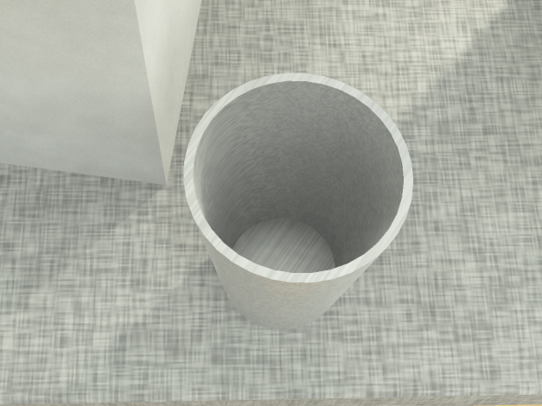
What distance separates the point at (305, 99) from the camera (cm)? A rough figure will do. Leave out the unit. 29
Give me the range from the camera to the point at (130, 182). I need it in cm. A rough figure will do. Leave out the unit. 37
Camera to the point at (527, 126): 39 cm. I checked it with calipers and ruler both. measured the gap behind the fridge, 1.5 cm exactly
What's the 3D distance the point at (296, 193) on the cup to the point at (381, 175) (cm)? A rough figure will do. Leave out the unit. 6
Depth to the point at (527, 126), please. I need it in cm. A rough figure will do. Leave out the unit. 39
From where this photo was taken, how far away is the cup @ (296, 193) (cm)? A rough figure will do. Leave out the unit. 34
